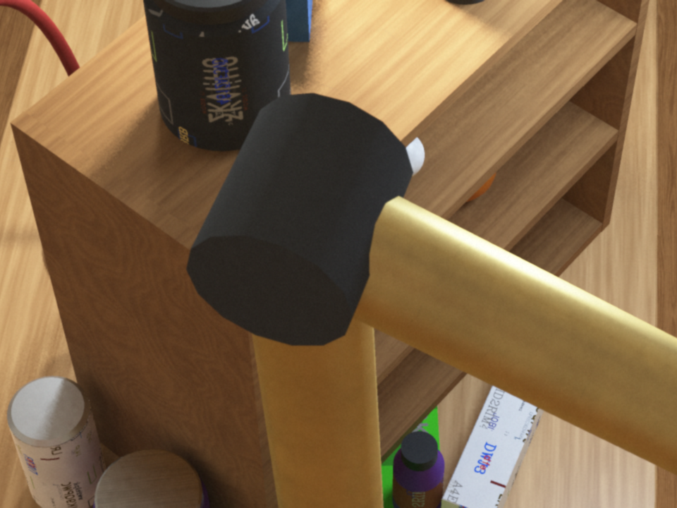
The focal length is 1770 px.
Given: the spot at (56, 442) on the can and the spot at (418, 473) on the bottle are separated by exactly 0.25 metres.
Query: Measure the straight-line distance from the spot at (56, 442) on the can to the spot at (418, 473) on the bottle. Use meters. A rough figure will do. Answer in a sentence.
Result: I get 0.25 metres.
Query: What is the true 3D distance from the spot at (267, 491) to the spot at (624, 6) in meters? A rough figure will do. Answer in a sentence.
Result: I get 0.42 metres.
